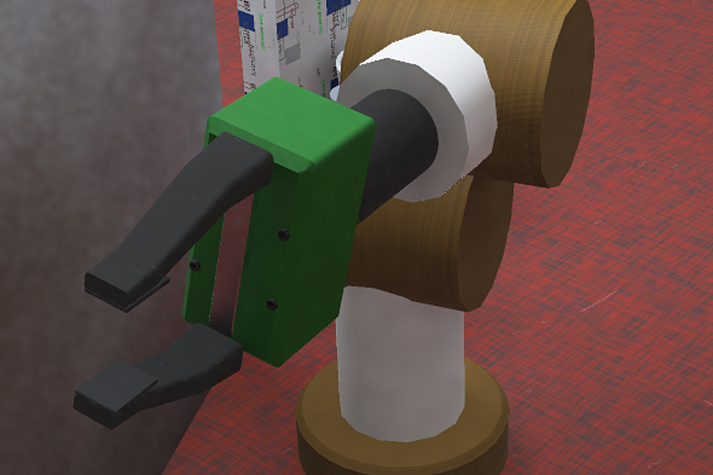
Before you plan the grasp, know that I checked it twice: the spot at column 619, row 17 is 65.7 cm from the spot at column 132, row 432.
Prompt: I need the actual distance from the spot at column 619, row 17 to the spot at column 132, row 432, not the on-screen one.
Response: 65.7 cm

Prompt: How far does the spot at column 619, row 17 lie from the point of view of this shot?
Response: ~135.1 cm

